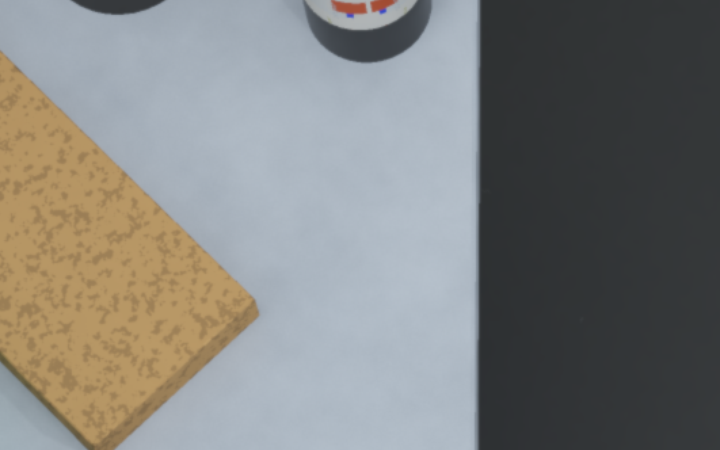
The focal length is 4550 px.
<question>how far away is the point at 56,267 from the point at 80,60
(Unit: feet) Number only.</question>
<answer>0.4</answer>
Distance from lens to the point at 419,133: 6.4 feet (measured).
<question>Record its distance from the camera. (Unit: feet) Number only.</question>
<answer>6.4</answer>
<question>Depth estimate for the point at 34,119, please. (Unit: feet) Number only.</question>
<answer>6.4</answer>
